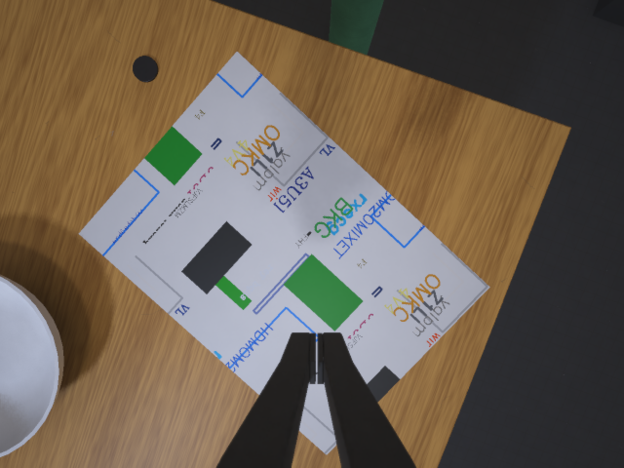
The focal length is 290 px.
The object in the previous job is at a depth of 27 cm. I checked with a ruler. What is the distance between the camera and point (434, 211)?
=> 25.2 cm.
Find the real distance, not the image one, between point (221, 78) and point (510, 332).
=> 101.3 cm.
